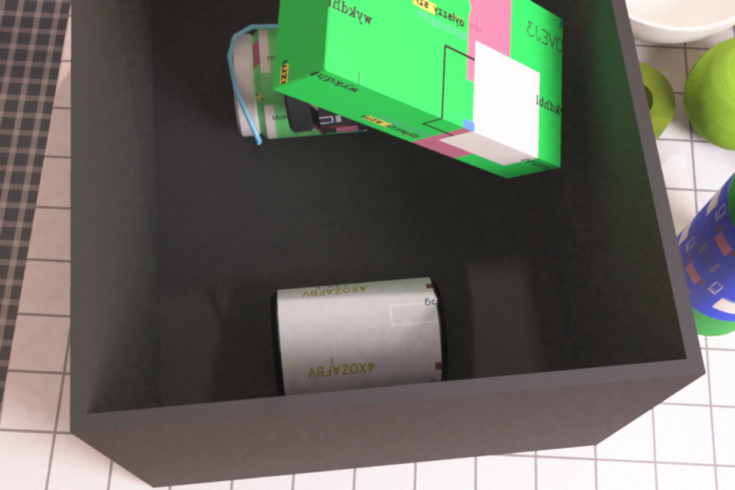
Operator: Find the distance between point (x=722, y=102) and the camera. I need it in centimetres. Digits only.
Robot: 70.9
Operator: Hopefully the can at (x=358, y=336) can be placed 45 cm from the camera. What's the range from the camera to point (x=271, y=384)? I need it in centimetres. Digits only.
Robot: 69.3
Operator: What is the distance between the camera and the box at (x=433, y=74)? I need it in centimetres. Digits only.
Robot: 50.9
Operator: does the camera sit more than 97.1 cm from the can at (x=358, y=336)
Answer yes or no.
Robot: No
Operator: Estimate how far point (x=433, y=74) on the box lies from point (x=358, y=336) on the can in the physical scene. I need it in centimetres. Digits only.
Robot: 19.2
